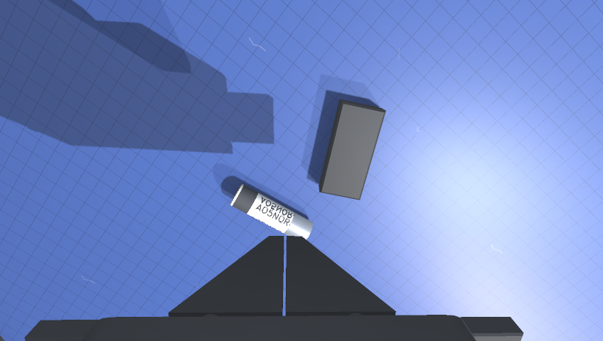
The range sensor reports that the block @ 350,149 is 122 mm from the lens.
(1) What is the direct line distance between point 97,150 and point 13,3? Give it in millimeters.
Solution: ~59 mm
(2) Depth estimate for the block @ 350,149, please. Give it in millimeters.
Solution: 122 mm
